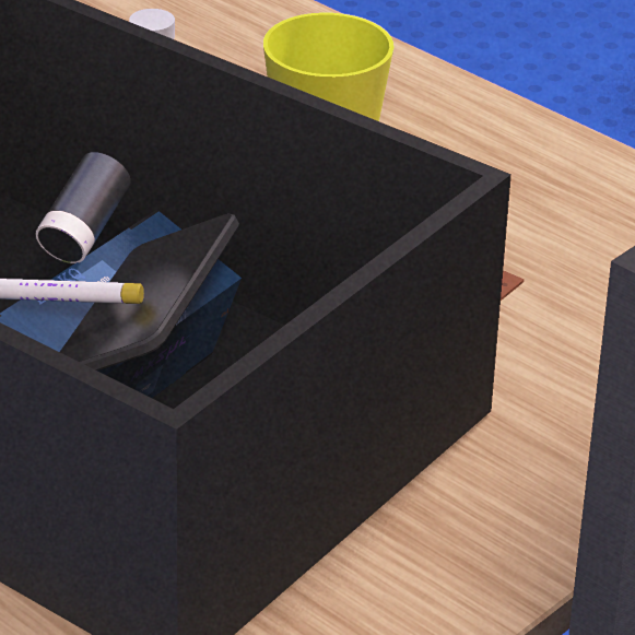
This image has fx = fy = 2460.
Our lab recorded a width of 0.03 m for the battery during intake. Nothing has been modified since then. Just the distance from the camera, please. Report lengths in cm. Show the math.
Physical size ≈ 3.0 cm (your figure)
Edge pixels: (60, 193), (106, 221)
Size in pixels = √((106 - 60)² + (221 - 193)²) = 54 px
Distance = focal length · physical size / size in pixels = 2460 · 3.0 / 54 = 136.7 cm
